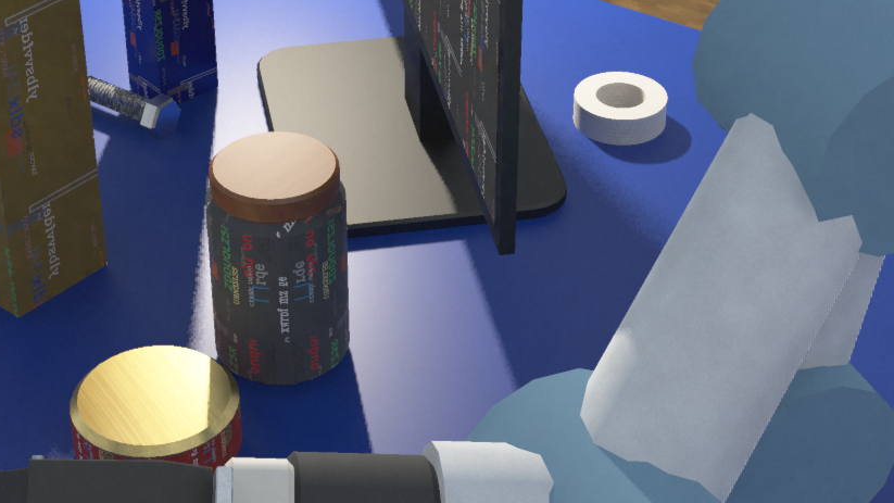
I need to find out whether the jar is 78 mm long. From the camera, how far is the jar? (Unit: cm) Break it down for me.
Physical size ≈ 13.4 cm
Edge pixels: (273, 131), (281, 384)
Size in pixels = √((281 - 273)² + (384 - 131)²) = 253 px
Focal length ≈ 1930 px
Distance from the camera = focal length × physical size / size in pixels = 1930 × 13.4 / 253 = 102.2 cm
